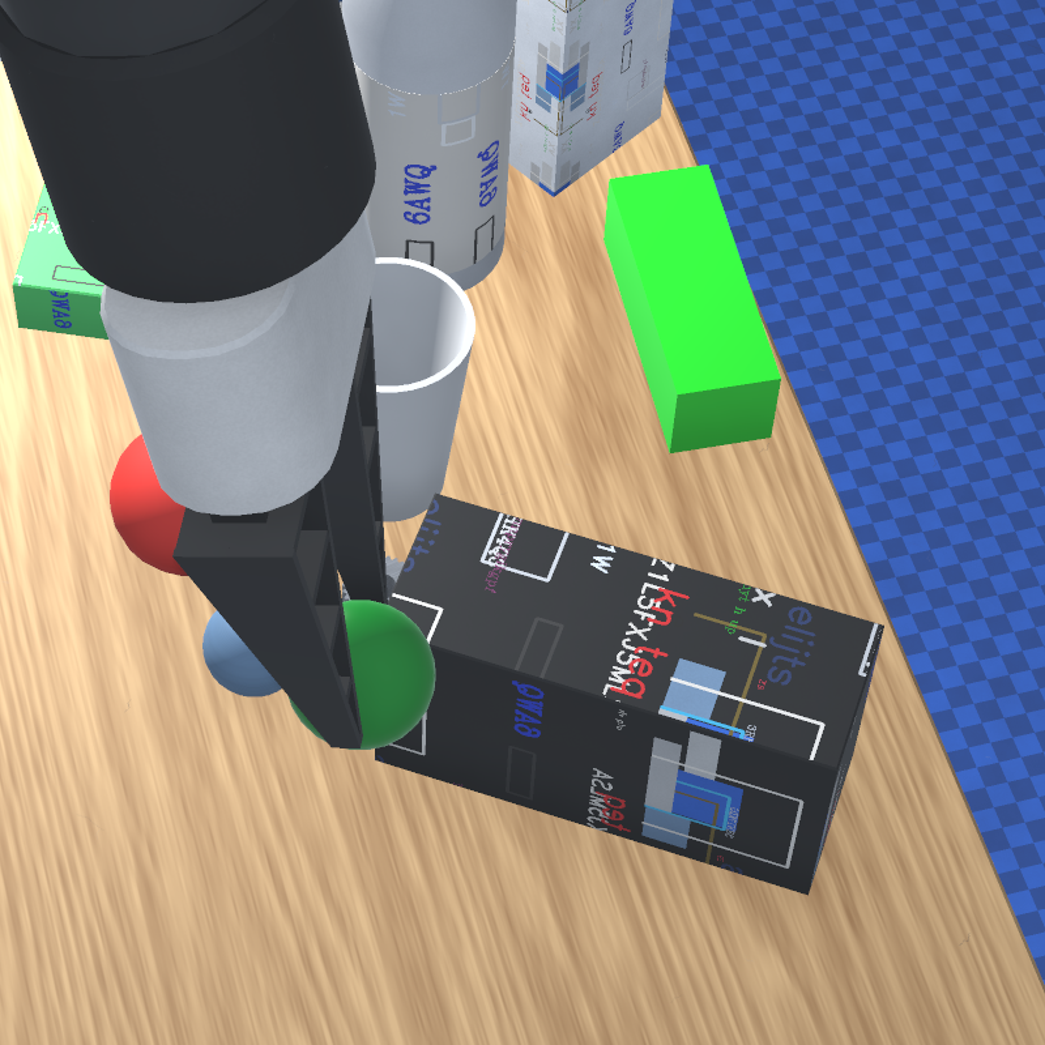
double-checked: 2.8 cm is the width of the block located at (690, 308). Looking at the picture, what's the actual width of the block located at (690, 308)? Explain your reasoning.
Real span ≈ 2.8 cm (as stated)
So the width is 2.8 cm.
